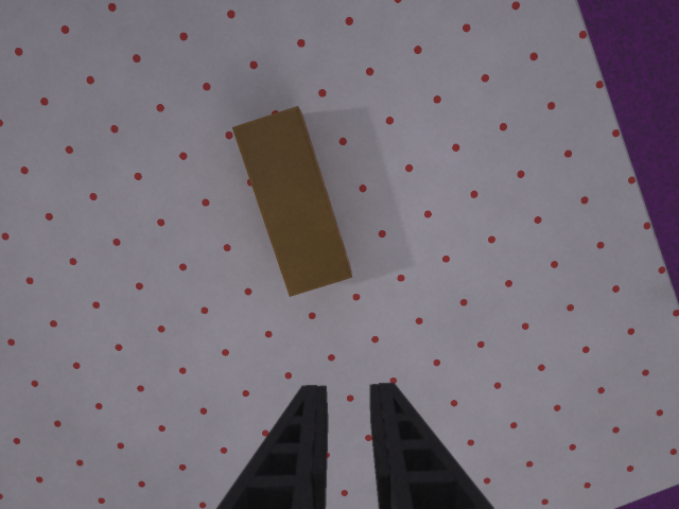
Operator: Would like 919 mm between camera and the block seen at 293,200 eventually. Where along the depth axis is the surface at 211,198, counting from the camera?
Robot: 253 mm.
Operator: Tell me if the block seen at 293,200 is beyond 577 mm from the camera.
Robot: Nope.
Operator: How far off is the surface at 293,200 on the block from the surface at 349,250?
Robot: 49 mm.
